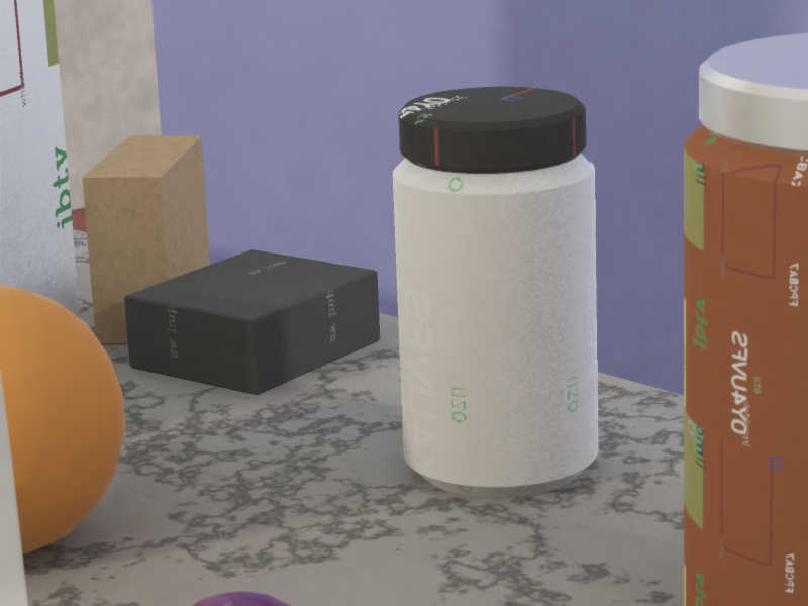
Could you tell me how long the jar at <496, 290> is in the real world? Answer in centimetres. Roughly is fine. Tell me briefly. That's around 12 cm.
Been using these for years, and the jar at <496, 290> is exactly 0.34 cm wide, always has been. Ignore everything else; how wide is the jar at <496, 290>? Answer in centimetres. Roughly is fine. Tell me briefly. That 0.34 cm doesn't fit this picture. I'd estimate 6 cm.
